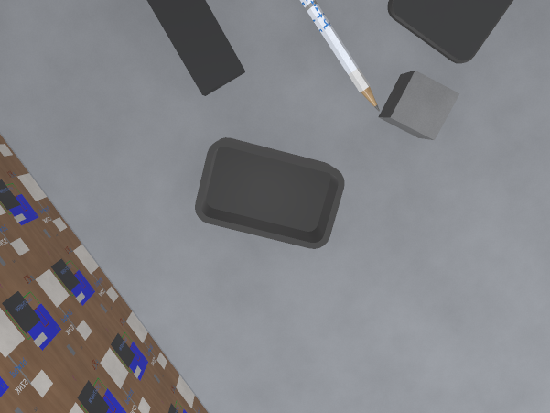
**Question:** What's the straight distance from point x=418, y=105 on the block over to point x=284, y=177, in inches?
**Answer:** 4.4

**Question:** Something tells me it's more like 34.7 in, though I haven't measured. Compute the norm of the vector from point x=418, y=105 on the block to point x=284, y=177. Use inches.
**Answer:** 4.4

